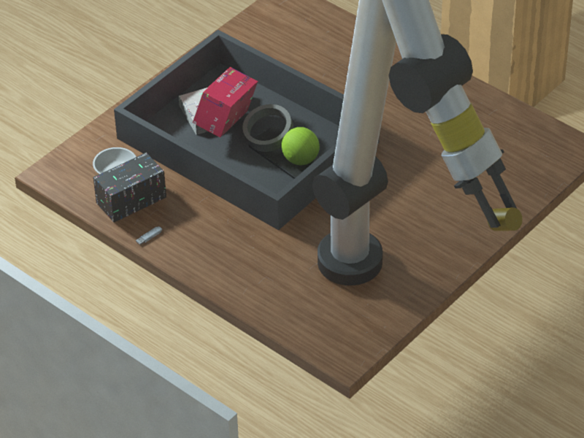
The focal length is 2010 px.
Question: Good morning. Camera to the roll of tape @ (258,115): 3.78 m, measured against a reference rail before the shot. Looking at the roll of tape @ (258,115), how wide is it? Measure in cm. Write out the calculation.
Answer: Depth: about 378.0 cm (your figure)
Edges: (245, 136), (291, 119)
Apparent span = sqrt((291 - 245)^2 + (136 - 119)^2) = 49 px
True span = depth * apparent span / focal length = 378.0 * 49 / 2010 = 9.2 cm
